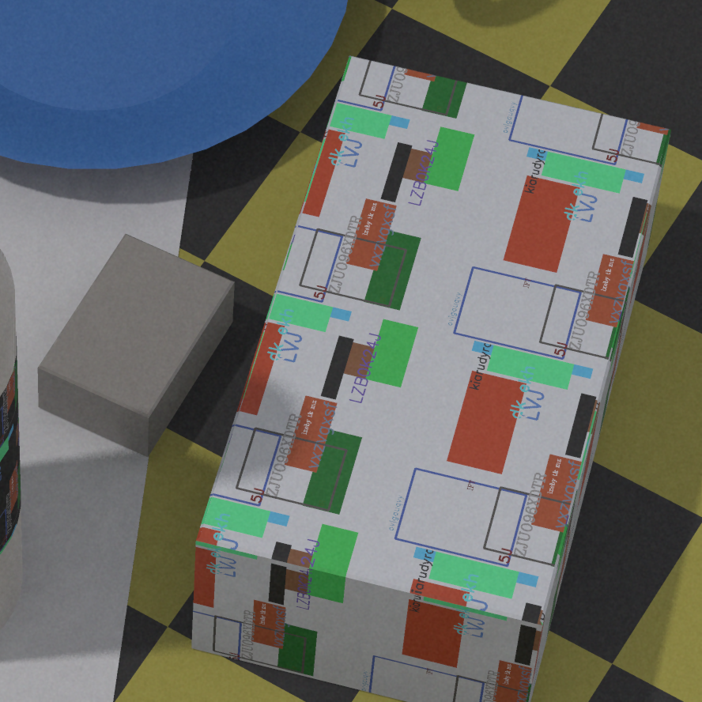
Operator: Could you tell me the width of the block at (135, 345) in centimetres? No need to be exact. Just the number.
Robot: 4
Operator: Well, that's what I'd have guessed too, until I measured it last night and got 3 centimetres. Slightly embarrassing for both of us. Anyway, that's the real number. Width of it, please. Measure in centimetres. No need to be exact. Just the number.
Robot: 3
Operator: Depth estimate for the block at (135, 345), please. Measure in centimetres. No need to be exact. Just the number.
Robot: 90
